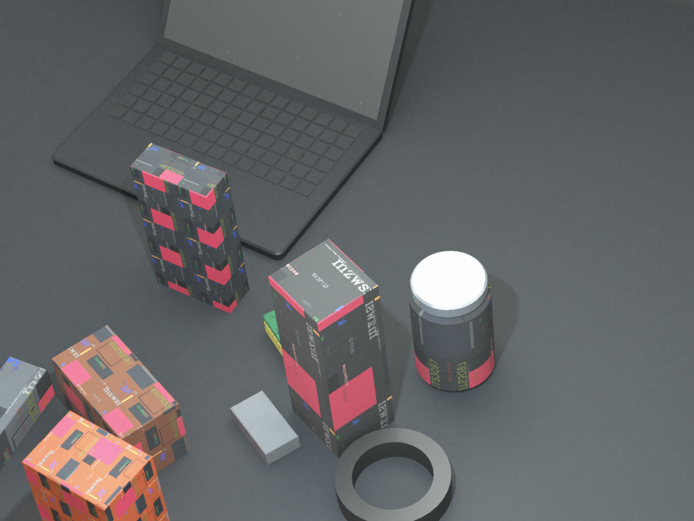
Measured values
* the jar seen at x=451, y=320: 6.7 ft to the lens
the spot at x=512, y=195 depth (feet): 7.5
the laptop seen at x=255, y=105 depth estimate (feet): 7.9
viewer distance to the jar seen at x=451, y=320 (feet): 6.7
